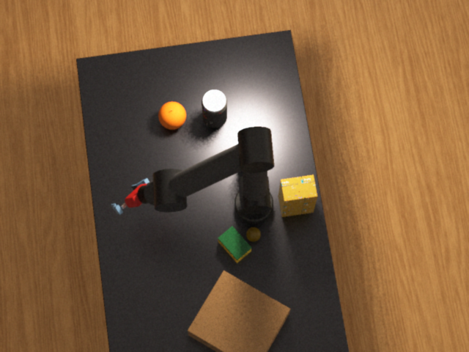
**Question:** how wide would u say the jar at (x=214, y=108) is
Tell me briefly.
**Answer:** Somewhere near 0.07 m.

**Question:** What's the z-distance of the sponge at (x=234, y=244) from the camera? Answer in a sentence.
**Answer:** That's 3.17 m.

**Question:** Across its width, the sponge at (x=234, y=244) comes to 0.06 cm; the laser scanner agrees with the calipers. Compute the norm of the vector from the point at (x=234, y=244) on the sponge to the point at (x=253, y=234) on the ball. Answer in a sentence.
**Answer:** They're about 0.06 m apart.

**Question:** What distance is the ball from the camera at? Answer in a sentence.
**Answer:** I'd say 3.18 m.

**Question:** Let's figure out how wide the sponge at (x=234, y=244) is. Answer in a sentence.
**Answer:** It looks closer to 0.06 m, so I'd double-check that 0.06 cm.

